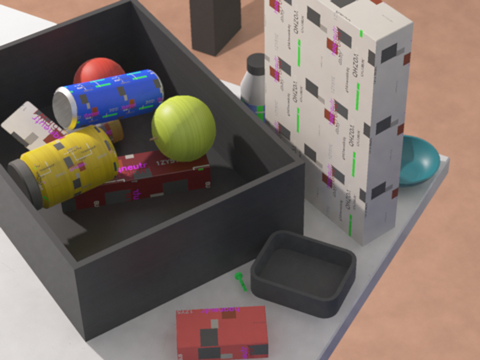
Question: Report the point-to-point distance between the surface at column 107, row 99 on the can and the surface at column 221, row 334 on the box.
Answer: 0.34 meters

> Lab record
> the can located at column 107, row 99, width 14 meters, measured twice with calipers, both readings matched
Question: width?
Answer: About 0.05 meters, going by the photo. Is 14 meters a typo?

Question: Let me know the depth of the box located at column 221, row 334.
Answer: 1.43 meters

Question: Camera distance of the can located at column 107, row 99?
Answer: 1.57 meters

